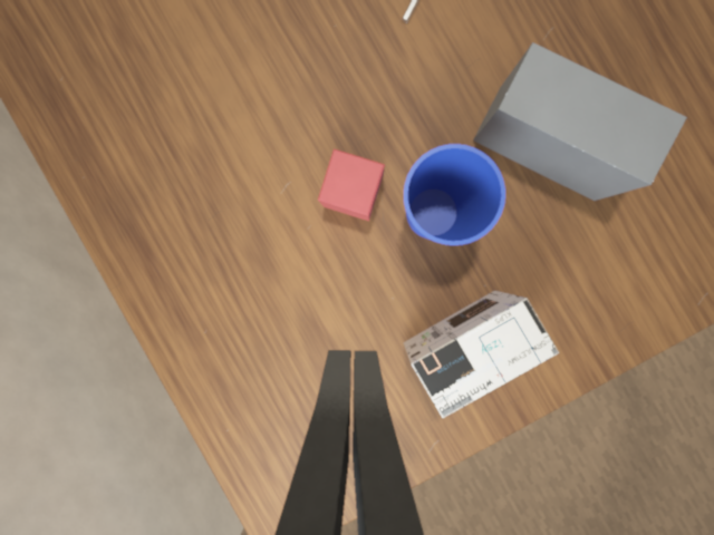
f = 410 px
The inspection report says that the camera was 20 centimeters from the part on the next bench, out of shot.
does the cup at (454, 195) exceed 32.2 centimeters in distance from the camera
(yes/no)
yes

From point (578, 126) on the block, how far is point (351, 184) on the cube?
18.9 centimeters

